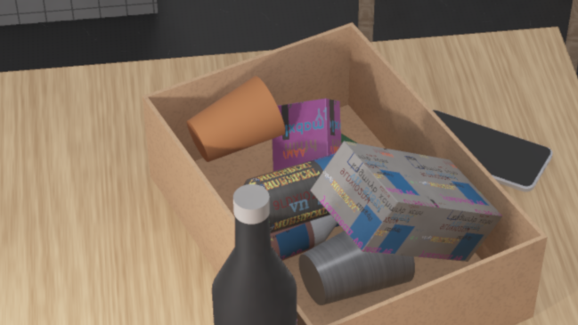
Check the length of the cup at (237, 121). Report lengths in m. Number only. 0.1
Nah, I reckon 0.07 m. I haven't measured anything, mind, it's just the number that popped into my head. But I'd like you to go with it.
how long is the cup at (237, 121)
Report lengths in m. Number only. 0.1
